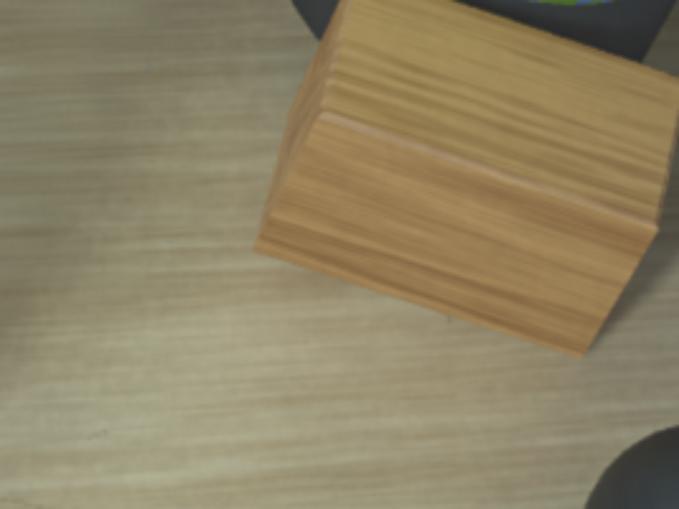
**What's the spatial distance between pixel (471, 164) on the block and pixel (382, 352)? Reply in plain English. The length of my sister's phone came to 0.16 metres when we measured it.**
Close to 0.05 metres.

